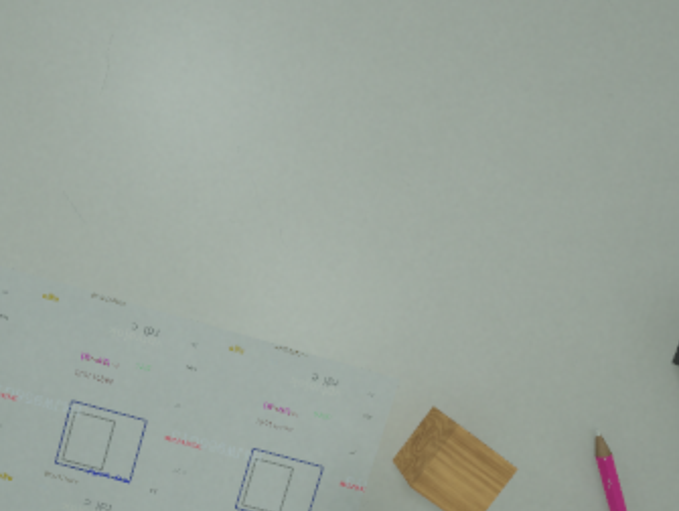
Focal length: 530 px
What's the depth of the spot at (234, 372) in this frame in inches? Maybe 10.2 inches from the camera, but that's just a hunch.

It's roughly 9.3 inches from the lens.

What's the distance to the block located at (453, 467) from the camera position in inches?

The camera is 8.6 inches from the block located at (453, 467).

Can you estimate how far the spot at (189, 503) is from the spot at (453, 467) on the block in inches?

I get 4.8 inches.

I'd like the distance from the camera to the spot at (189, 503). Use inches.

Depth: 9.1 inches.

